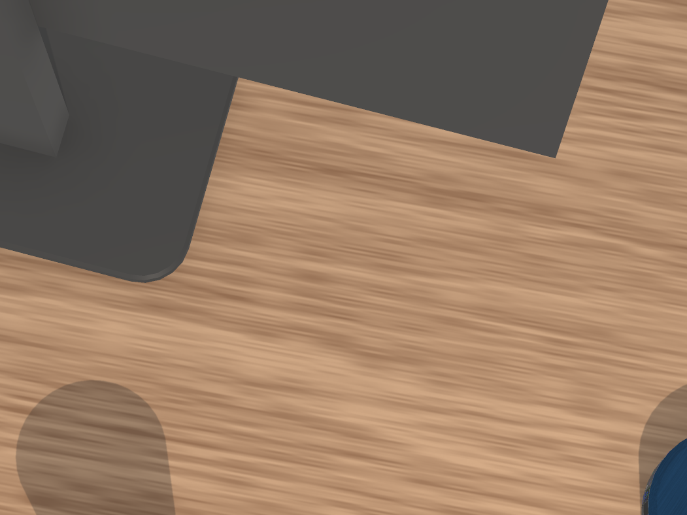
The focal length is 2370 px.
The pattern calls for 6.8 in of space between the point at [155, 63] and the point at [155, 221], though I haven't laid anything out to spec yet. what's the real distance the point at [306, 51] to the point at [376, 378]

~9.7 in

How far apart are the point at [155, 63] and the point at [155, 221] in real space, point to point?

~3.5 in

